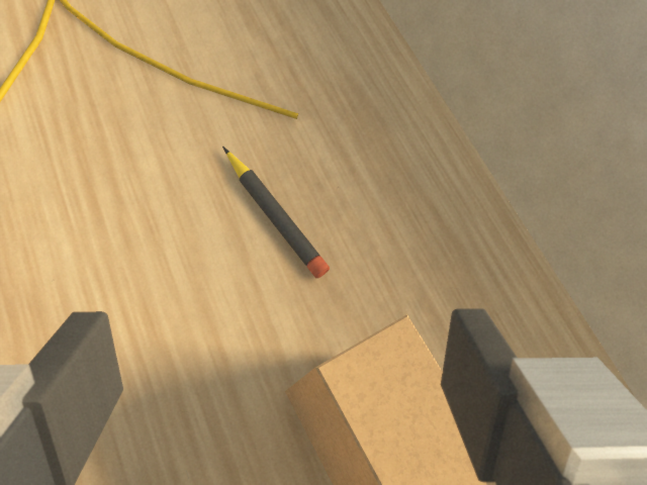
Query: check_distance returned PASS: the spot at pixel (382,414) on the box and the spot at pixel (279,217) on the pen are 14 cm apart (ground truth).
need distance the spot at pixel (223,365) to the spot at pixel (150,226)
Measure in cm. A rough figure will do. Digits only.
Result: 9
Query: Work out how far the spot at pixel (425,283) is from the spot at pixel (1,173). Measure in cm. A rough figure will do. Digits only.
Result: 25
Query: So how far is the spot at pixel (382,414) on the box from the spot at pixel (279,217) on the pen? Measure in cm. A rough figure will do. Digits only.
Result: 14
